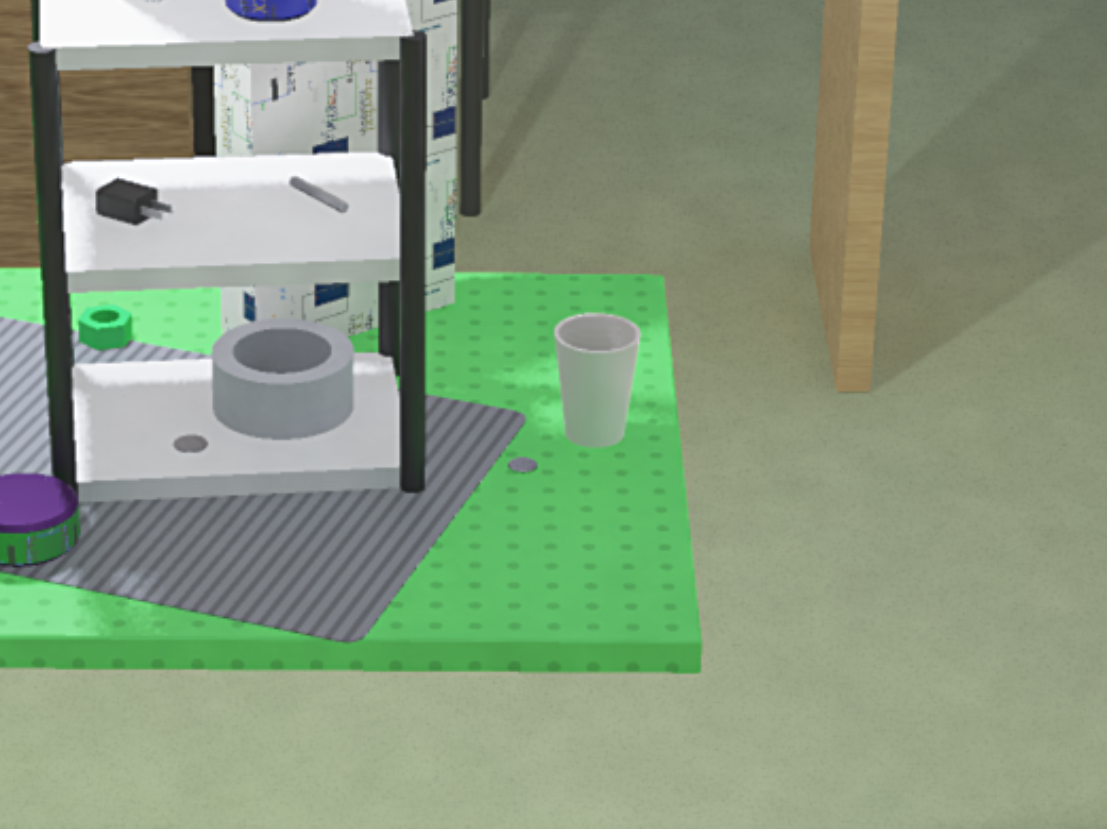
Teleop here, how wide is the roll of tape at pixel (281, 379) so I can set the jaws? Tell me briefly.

Probably around 10 centimeters.

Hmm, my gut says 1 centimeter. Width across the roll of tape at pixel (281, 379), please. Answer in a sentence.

That'd be about 10 centimeters.

